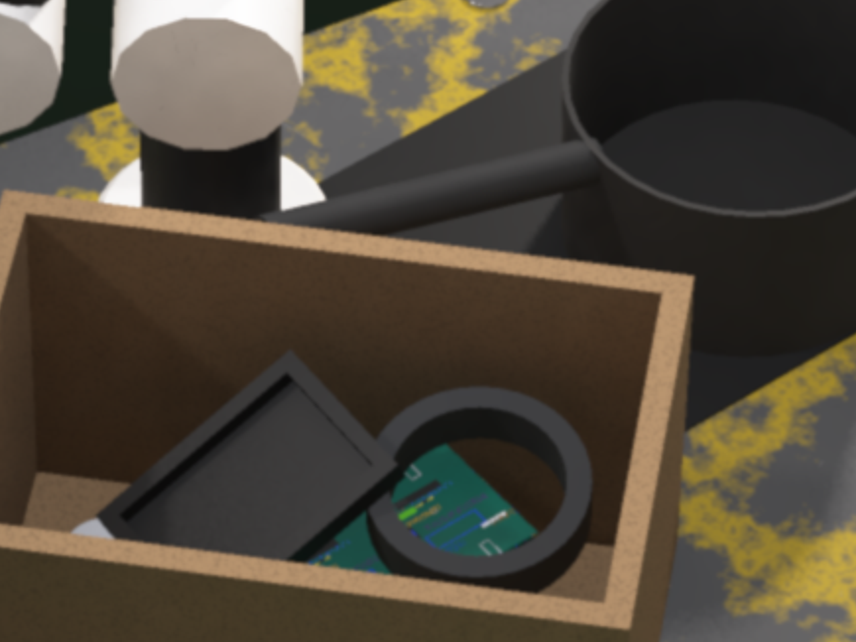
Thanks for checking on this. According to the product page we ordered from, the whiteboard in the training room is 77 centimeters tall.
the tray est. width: 9 centimeters
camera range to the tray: 281 centimeters
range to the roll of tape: 283 centimeters
